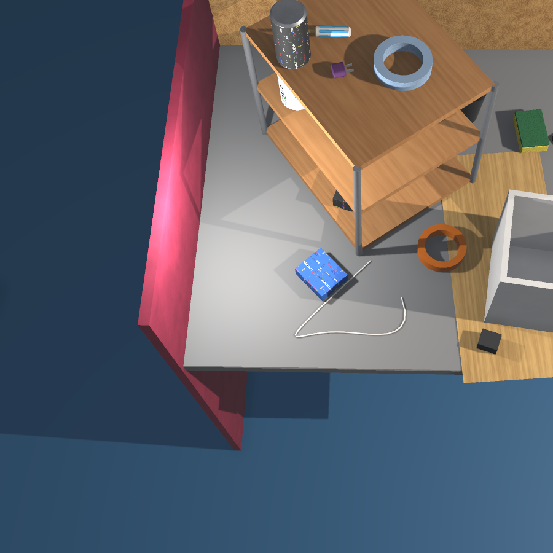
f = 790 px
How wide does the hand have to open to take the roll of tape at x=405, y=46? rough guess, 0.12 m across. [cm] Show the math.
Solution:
Depth ≈ 148.7 cm
Endpoints: (373, 63), (432, 63)
Span in the image = 432 - 373 = 59 px
Actual span = depth * span in the image / focal length = 148.7 * 59 / 790 = 11.1 cm
